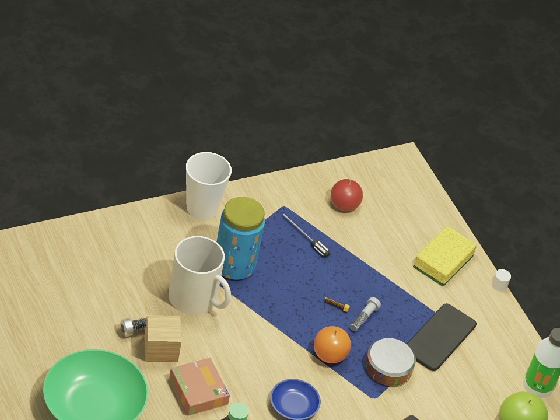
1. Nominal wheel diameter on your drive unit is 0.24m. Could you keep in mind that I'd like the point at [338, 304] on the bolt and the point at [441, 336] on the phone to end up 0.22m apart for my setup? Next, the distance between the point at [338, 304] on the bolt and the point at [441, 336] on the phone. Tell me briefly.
Looks like 0.19m.
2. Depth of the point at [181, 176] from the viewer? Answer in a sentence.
I'd estimate 4.35m.
